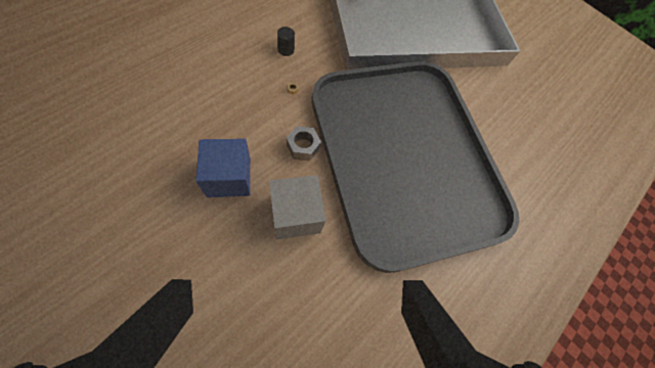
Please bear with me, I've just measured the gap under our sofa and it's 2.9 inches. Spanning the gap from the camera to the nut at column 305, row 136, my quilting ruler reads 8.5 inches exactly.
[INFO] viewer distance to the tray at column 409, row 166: 8.6 inches
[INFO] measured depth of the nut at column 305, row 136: 8.5 inches
